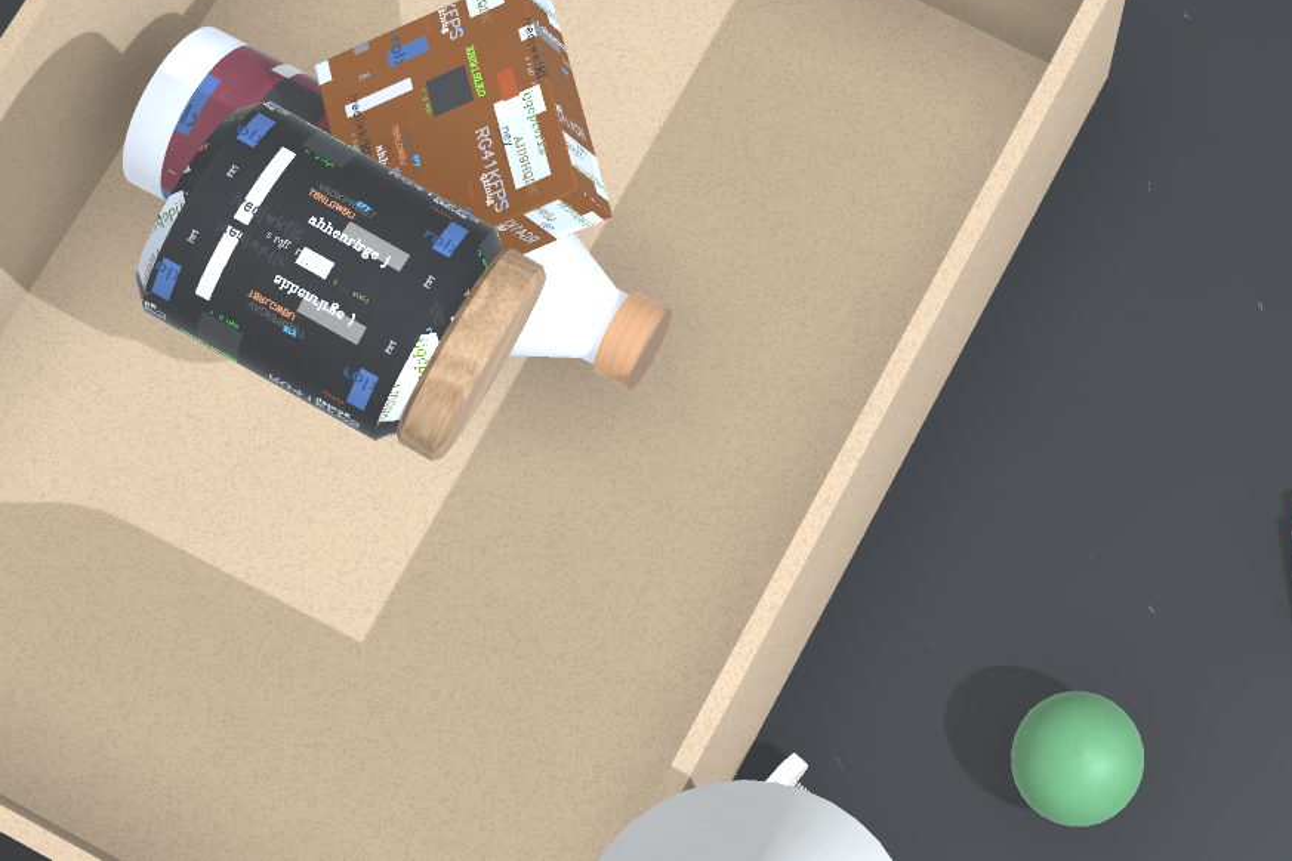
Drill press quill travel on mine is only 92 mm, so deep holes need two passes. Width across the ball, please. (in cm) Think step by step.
Distance from the camera ≈ 94.4 cm
Opposite edges: (1030, 711), (1124, 805)
Apparent size = sqrt((1124 - 1030)^2 + (805 - 711)^2) = 133 px
Focal length ≈ 2970 px
Actual size = distance from the camera * apparent size / focal length = 94.4 * 133 / 2970 = 4.2 cm
